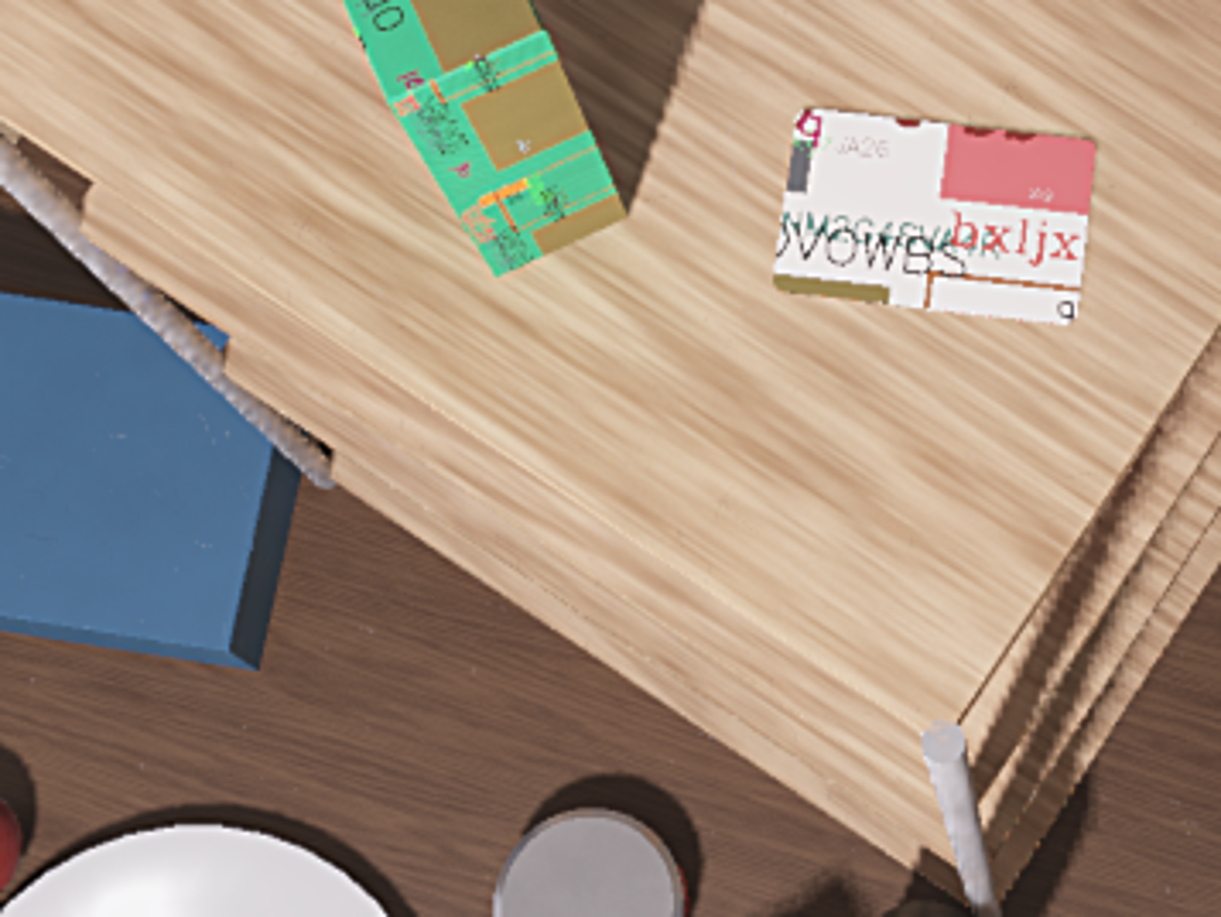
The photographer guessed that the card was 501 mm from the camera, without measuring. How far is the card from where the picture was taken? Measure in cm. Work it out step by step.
Actual size ≈ 8.5 cm
Edge pixels: (786, 199), (1085, 233)
Size in the image = √((1085 − 786)² + (233 − 199)²) = 301 px
Focal length ≈ 3680 px
Distance from the camera = focal length × actual size / size in the image = 3680 × 8.5 / 301 = 103.9 cm
